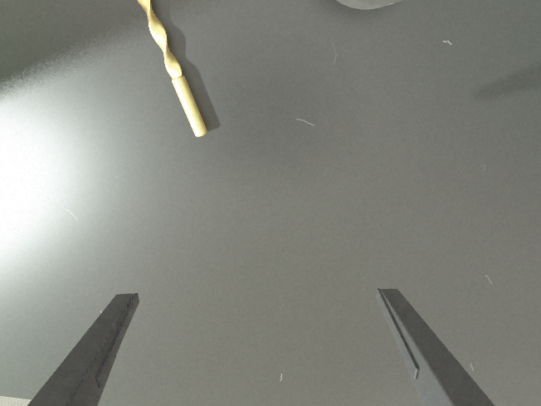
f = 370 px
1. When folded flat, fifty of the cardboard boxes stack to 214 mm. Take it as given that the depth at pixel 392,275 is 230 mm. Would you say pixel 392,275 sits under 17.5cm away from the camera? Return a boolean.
False
